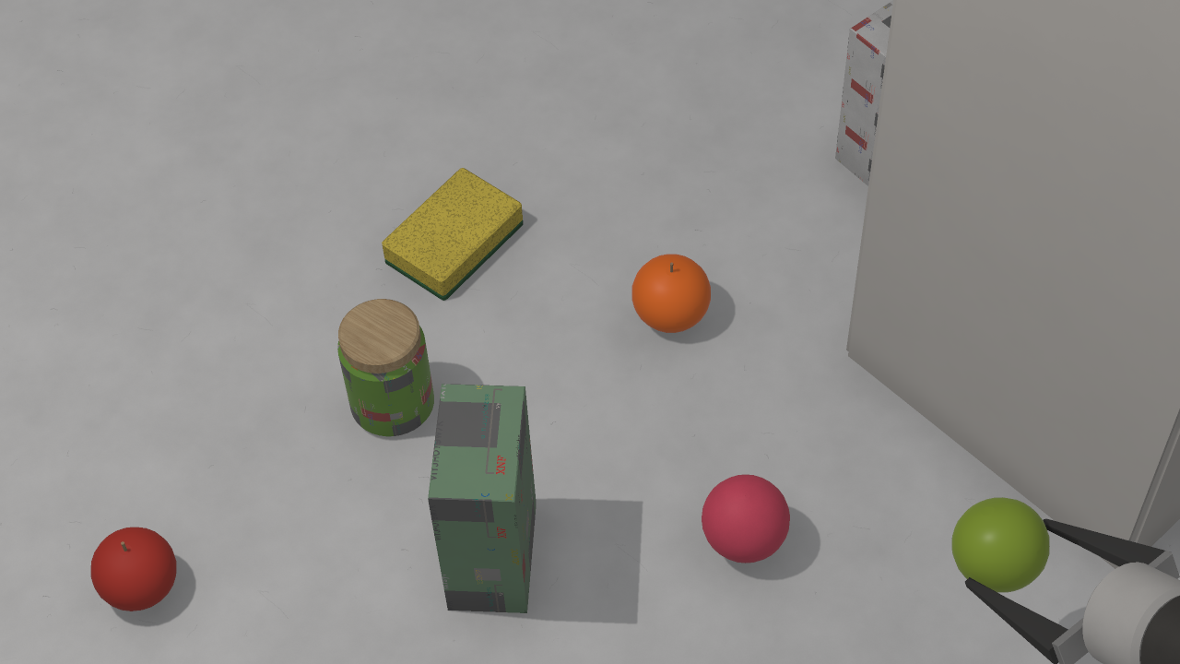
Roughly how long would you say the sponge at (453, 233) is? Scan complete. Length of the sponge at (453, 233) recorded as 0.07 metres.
0.07 metres end to end.

